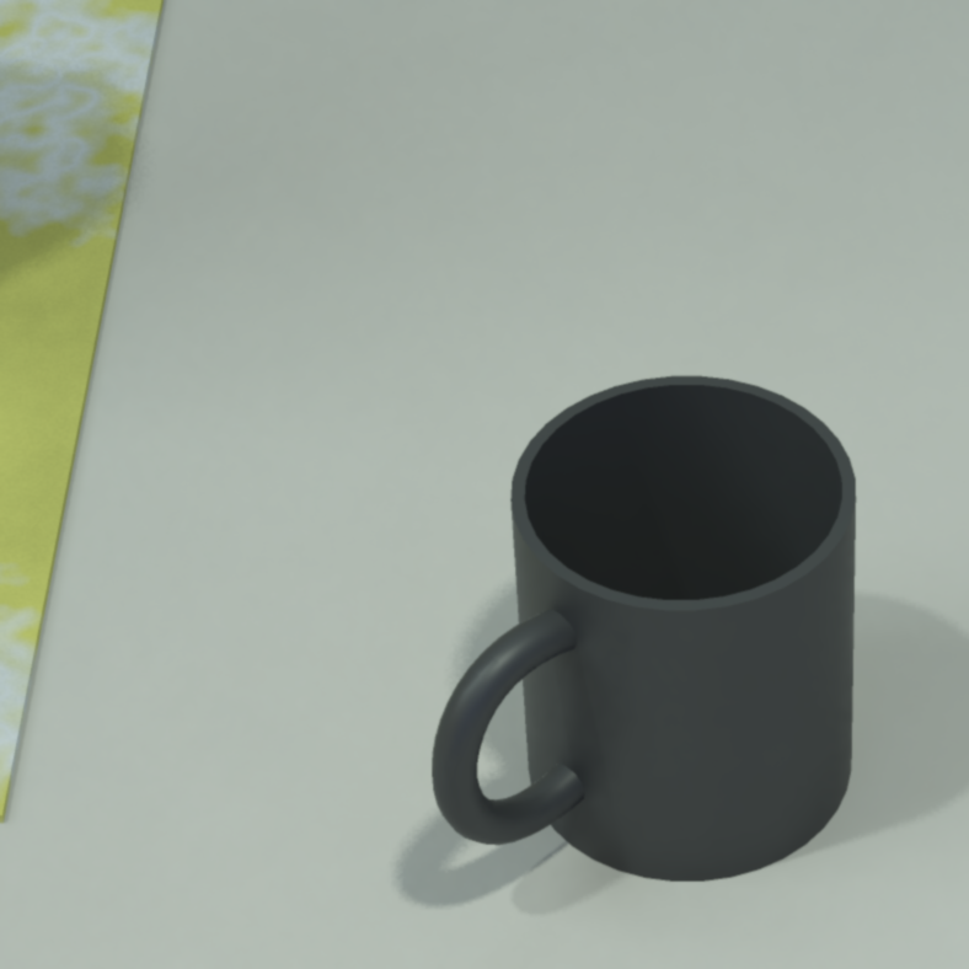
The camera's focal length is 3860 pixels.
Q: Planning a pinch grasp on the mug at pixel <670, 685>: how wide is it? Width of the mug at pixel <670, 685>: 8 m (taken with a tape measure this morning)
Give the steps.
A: 8 m can't be right, so I'll go by the picture.
Distance from the camera: about 84.3 cm
Endpoints: (516, 592), (852, 663)
Span in pixels = sqrt((852 - 516)^2 + (663 - 592)^2) = 343 px
Actual span = distance from the camera * span in pixels / focal length = 84.3 * 343 / 3860 = 7.5 cm
